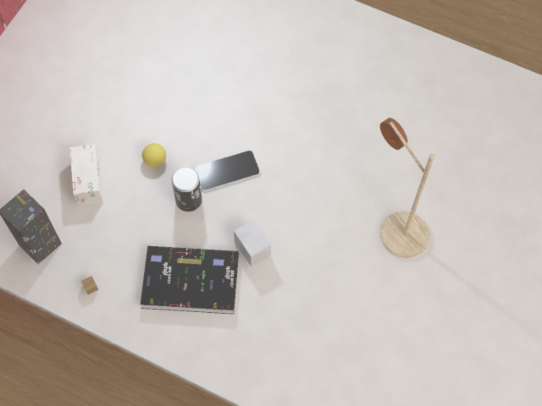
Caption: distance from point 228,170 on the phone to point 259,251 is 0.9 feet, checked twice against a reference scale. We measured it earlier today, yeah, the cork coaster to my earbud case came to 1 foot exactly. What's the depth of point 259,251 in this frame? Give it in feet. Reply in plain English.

Depth: 7.6 feet.

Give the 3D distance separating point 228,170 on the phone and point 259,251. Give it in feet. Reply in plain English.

I'll go with the given 0.9 feet.

